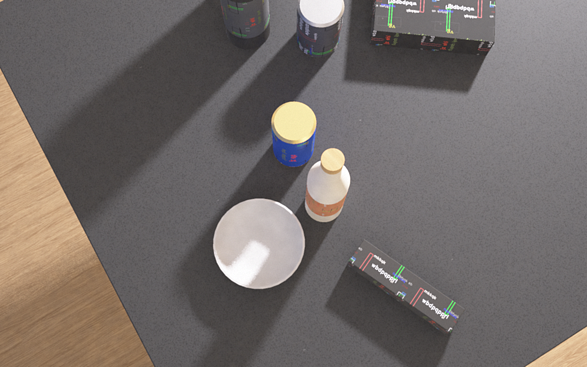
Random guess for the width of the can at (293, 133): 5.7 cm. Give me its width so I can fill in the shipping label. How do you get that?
Distance from the camera ~ 97.7 cm
Endpoints: (272, 134), (314, 134)
Size in pixels = 314 - 272 = 42 px
Focal length ~ 670 px
Physical size = distance from the camera * size in pixels / focal length = 97.7 * 42 / 670 = 6.1 cm
